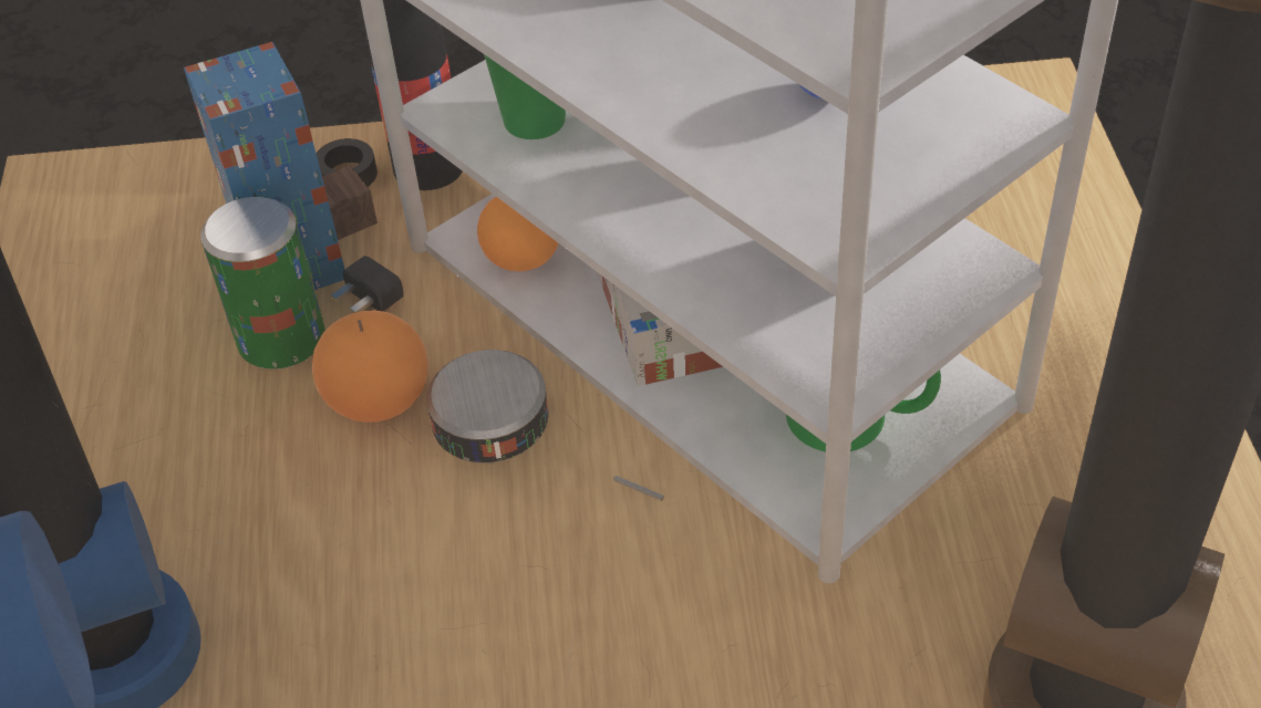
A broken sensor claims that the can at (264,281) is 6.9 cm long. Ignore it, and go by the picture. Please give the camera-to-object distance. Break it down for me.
Real size ≈ 13.1 cm
Edge pixels: (238, 199), (293, 365)
Size in pixels = √((293 - 238)² + (365 - 199)²) = 175 px
Focal length ≈ 1620 px
Distance from the camera = focal length · real size / size in pixels = 1620 · 13.1 / 175 = 121.3 cm
